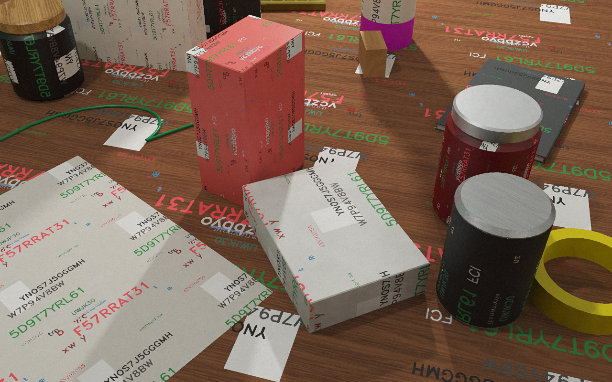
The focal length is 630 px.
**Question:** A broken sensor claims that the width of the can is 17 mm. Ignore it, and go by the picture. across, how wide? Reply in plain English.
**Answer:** 71 mm or so.

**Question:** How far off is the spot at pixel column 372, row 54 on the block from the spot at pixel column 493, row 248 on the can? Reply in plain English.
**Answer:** Looks like 417 mm.

